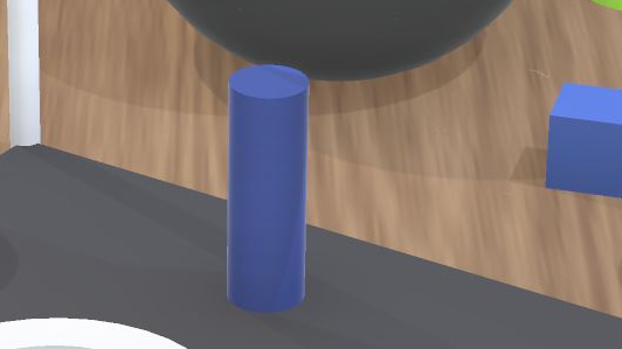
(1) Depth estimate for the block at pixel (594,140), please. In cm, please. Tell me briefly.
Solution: 122.9 cm.
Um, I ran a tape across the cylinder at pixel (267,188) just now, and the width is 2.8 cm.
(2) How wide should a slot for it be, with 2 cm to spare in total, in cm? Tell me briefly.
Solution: That comes to 4.8 cm.
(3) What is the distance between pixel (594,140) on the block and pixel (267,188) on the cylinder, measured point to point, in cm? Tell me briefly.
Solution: I get 17.6 cm.
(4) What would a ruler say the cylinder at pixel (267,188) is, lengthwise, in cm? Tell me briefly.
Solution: 9.2 cm end to end.
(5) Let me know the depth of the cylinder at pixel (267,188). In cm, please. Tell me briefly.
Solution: The camera is 111.5 cm from the cylinder at pixel (267,188).
